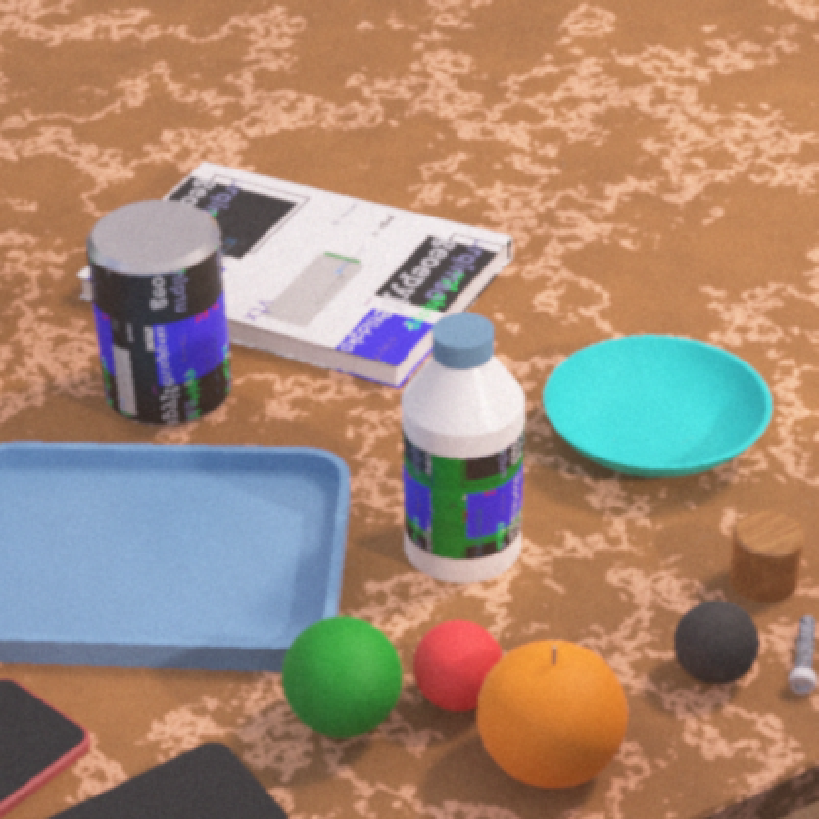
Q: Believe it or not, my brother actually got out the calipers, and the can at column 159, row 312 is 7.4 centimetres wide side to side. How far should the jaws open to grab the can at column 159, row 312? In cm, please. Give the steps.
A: True span ≈ 7.4 cm (as stated)
No estimate is needed, so the answer is 7.4 cm.
